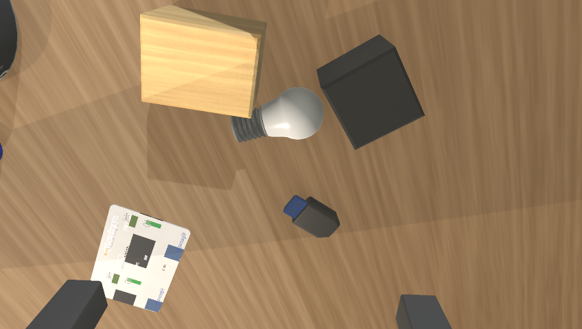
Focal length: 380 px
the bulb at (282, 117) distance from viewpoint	19 centimeters
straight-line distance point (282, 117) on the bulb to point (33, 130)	15 centimeters
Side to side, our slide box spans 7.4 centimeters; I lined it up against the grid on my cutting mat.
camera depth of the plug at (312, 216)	23.6 centimeters
